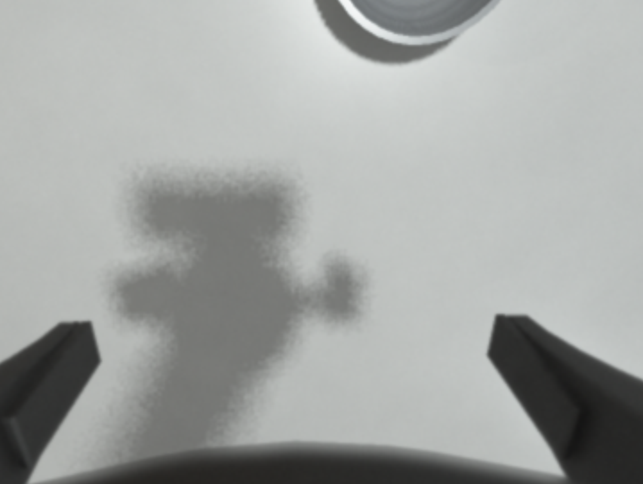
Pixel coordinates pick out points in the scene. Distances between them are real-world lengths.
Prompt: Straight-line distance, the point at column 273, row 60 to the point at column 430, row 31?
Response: About 2.9 in.

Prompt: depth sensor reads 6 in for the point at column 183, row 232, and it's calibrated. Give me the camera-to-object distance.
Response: 6 in.

